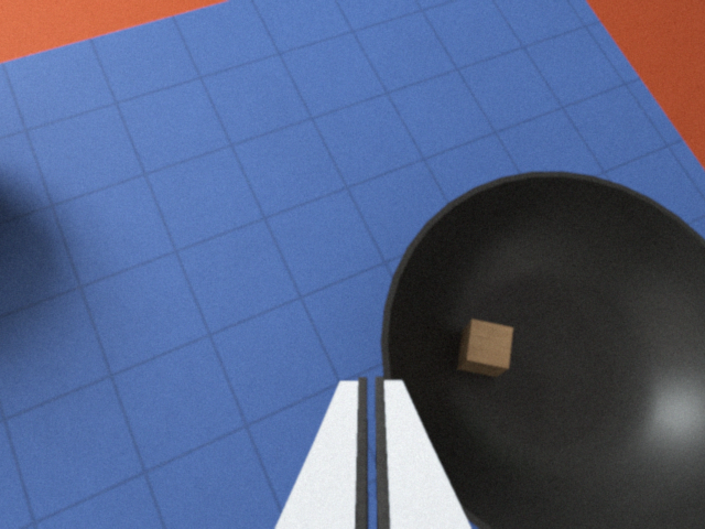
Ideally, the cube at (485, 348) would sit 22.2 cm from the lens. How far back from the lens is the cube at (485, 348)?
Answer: 29.7 cm.
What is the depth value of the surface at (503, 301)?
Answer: 32.8 cm.
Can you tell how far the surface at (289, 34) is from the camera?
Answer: 38.5 cm.
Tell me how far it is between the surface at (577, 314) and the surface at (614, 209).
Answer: 5.8 cm.
